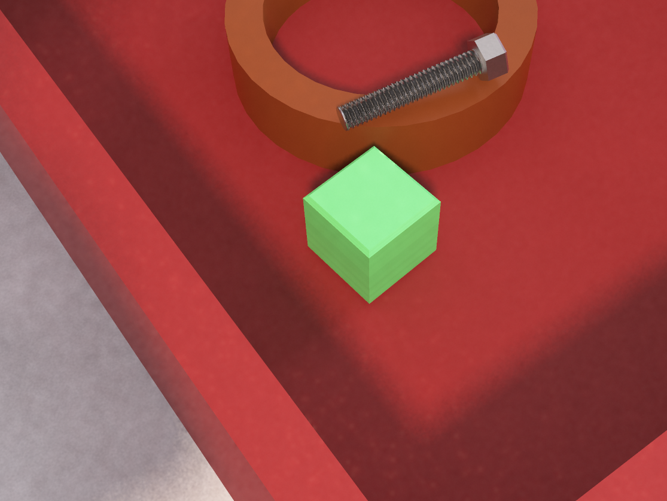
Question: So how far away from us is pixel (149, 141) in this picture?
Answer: 32.2 cm.

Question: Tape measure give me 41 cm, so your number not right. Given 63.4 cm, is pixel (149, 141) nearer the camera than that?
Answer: Yes.

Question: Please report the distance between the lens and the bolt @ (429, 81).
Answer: 36.8 cm.

